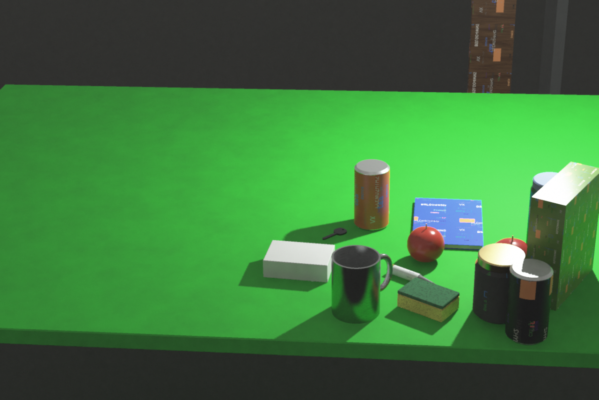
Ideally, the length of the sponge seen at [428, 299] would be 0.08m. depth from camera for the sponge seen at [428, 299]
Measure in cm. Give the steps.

Actual span ≈ 9.9 cm
Endpoints: (398, 289), (456, 309)
Apparent span = sqrt((456 - 398)^2 + (309 - 289)^2) = 61 px
Focal length ≈ 1100 px
Distance from the camera = focal length * actual span / apparent span = 1100 * 9.9 / 61 = 178.5 cm
